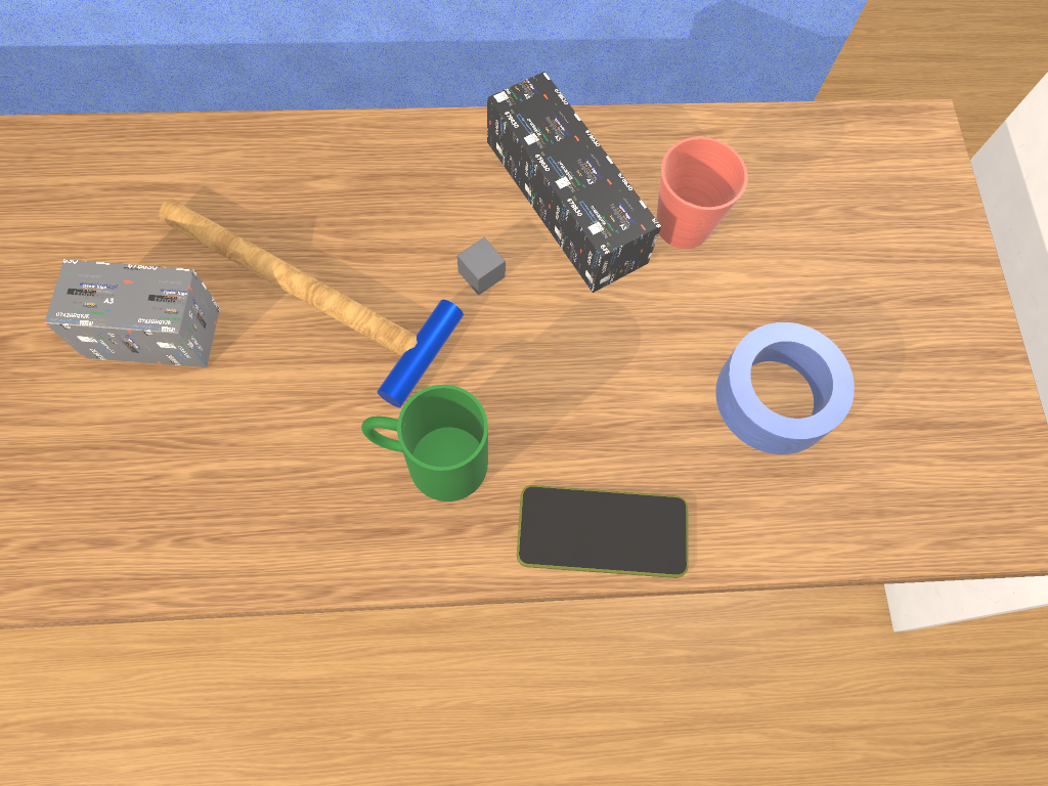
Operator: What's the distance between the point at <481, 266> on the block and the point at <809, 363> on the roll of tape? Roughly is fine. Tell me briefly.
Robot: 13 inches or so.
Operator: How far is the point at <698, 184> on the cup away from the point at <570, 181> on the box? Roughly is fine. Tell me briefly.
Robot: Close to 6 inches.
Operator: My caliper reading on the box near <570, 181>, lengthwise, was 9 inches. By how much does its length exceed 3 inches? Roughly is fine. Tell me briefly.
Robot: That would be 6 inches.
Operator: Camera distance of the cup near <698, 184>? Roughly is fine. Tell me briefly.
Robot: 34 inches.
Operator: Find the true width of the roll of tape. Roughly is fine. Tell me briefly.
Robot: 5 inches
